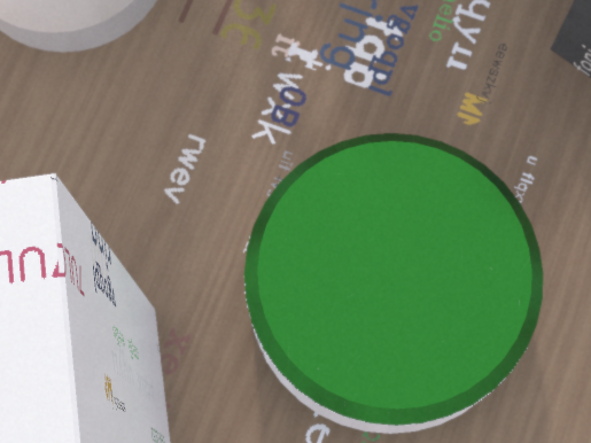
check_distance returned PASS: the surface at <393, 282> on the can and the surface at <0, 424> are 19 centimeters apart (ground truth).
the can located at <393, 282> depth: 42.6 centimeters
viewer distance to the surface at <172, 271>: 47.9 centimeters
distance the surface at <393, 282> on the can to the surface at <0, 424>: 19 centimeters
